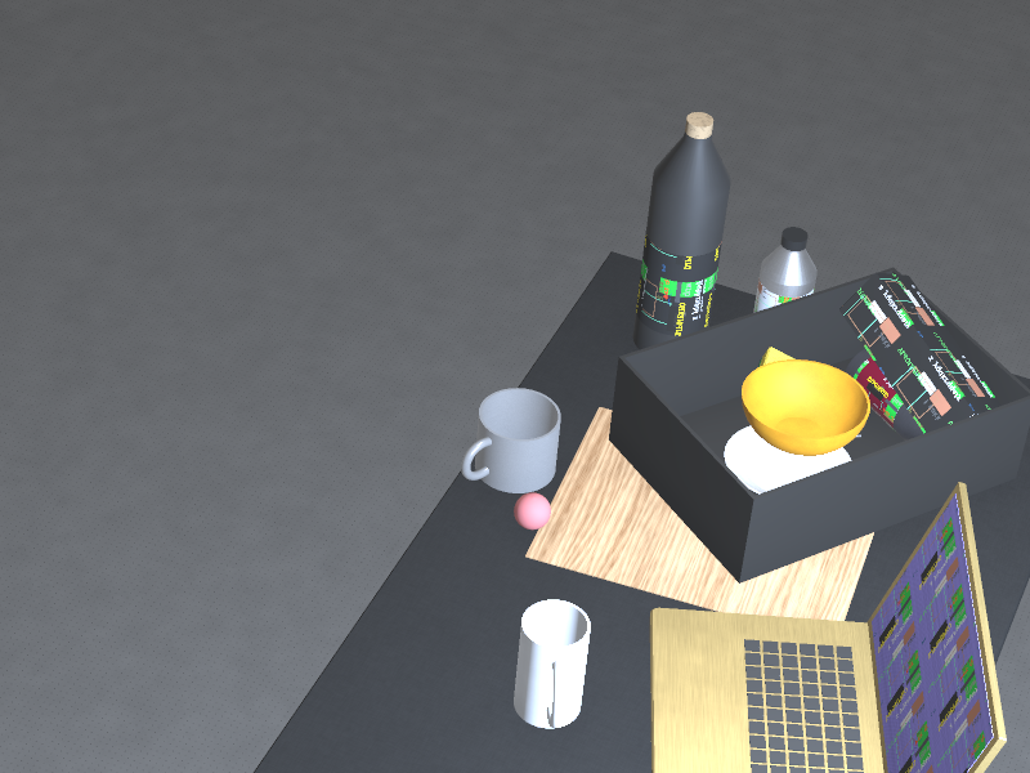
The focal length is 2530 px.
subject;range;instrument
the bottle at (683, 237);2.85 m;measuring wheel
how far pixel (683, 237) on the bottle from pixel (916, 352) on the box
About 0.29 m.

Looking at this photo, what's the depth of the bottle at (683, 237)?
2.85 m.

